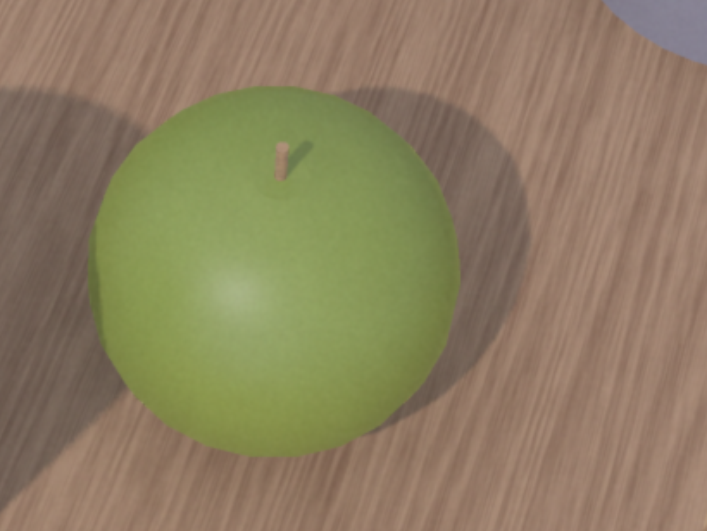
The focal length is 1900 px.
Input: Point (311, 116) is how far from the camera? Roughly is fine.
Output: About 0.39 meters.
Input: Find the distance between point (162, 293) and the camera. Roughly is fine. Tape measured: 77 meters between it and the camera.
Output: Roughly 0.38 meters. The 77 meters figure must have the wrong number or unit.
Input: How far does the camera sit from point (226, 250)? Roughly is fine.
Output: Point (226, 250) sits about 0.37 meters away.
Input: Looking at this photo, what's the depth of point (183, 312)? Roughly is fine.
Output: About 0.38 meters from the camera.
